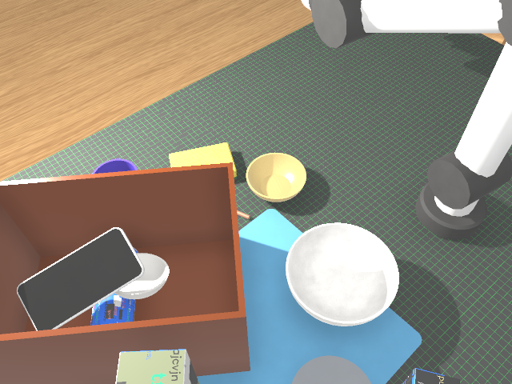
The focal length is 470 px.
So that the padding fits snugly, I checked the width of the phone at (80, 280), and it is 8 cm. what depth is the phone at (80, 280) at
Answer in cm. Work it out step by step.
Real size ≈ 8.0 cm (your figure)
Opposite edges: (65, 257), (94, 305)
Size in pixels = sqrt((94 - 65)^2 + (305 - 257)^2) = 56 px
Distance = focal length * real size / size in pixels = 470 * 8.0 / 56 = 67.1 cm
